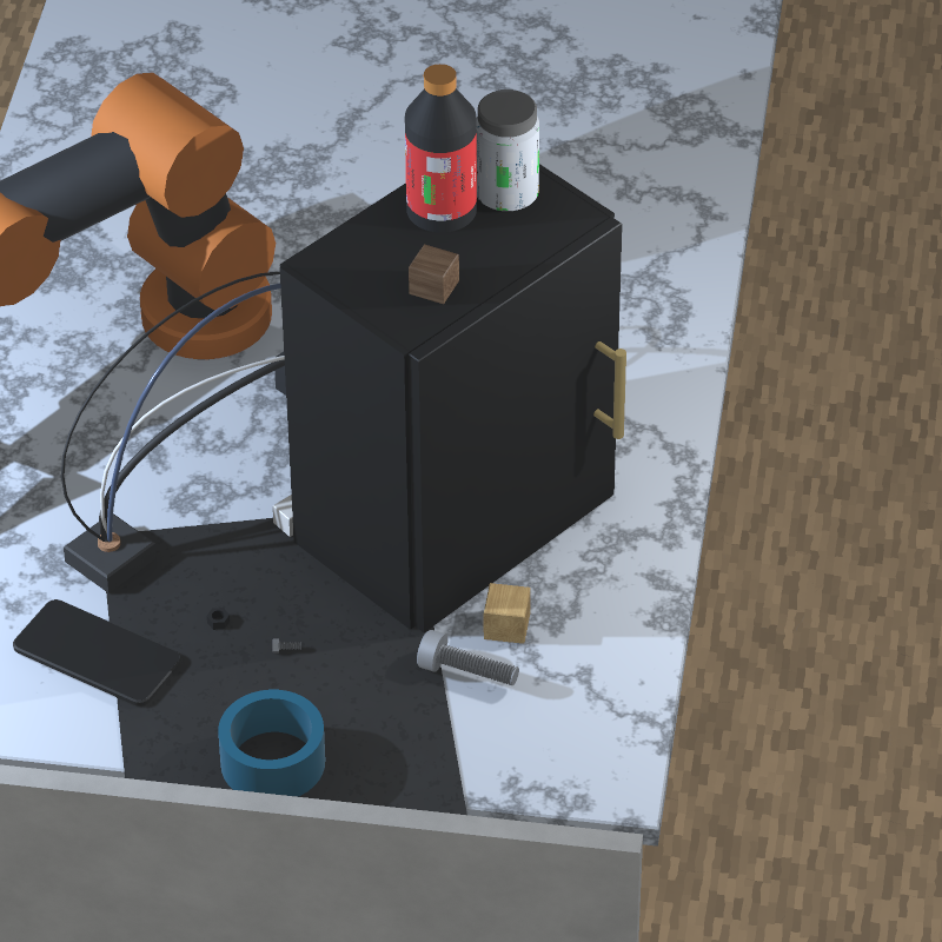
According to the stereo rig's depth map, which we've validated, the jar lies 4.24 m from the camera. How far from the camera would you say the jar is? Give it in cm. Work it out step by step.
Distance from the camera ≈ 424.0 cm (given)
There's nothing to calculate: the depth is 424.0 cm.
